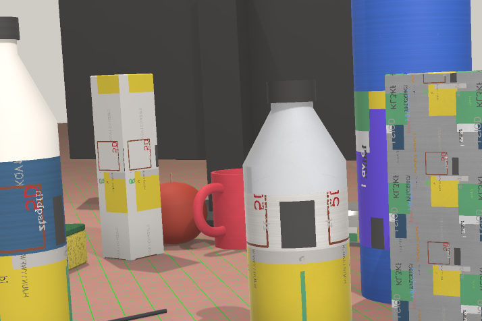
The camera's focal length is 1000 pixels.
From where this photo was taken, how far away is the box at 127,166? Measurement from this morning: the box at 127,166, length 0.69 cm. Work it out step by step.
0.69 cm can't be right, so I'll go by the picture.
Real size ≈ 17.6 cm
Opposite edges: (121, 74), (133, 259)
Apparent size = sqrt((133 - 121)^2 + (259 - 74)^2) = 185 px
Depth = focal length * real size / apparent size = 1000 * 17.6 / 185 = 95.1 cm
